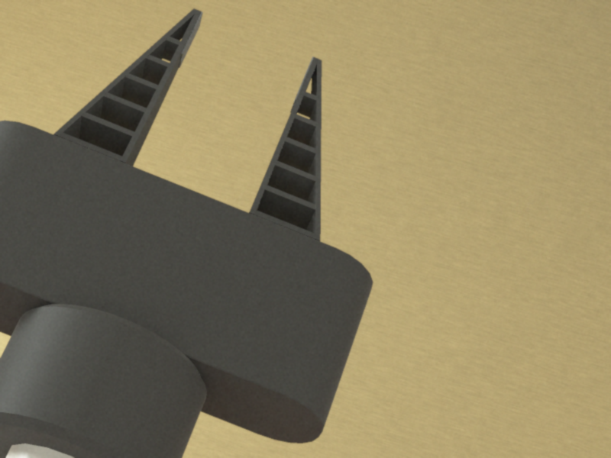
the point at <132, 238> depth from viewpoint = 47.1 centimeters
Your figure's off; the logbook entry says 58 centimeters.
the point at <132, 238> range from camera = 58 centimeters
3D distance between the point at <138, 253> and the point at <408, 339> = 145 centimeters
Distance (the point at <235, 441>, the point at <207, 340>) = 139 centimeters
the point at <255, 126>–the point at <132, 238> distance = 153.6 centimeters
